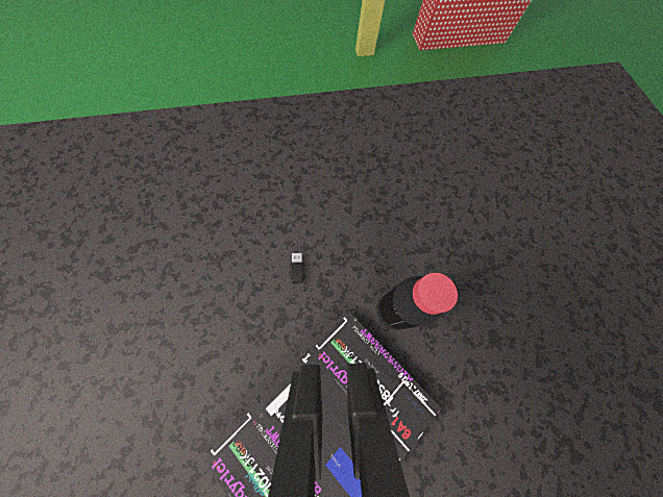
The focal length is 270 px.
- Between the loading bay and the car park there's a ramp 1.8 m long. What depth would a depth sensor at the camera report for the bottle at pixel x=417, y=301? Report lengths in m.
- 0.206 m
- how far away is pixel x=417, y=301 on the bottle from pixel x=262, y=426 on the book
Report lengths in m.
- 0.184 m
